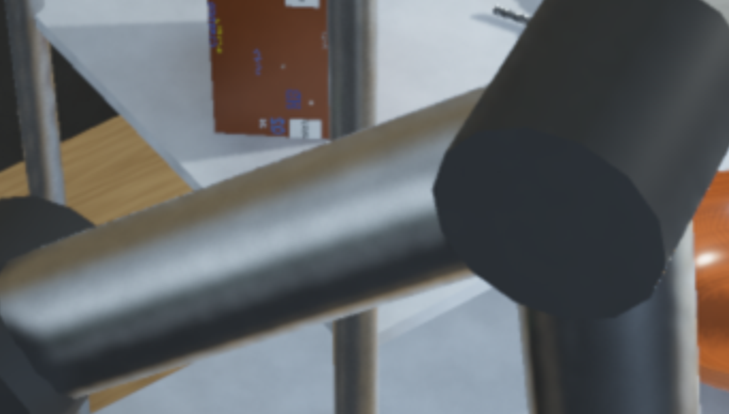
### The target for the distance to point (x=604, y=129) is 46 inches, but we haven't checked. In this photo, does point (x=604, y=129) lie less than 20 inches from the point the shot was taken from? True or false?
false

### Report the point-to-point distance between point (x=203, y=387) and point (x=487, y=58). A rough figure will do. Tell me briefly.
14 inches

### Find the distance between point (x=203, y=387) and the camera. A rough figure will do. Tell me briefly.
Looks like 63 inches.

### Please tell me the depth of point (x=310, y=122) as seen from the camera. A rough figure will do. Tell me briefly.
50 inches from the camera.

